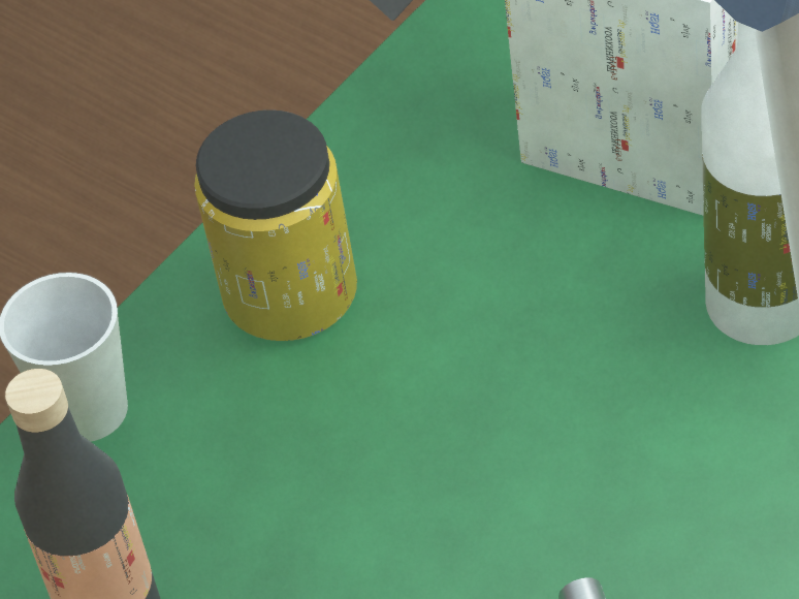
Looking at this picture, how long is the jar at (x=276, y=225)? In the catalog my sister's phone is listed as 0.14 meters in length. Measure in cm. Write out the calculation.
Depth ≈ 168.7 cm
Edges: (253, 112), (295, 339)
Apparent size = sqrt((295 - 253)^2 + (339 - 112)^2) = 231 px
Focal length ≈ 2630 px
Real size = depth * apparent size / focal length = 168.7 * 231 / 2630 = 14.8 cm
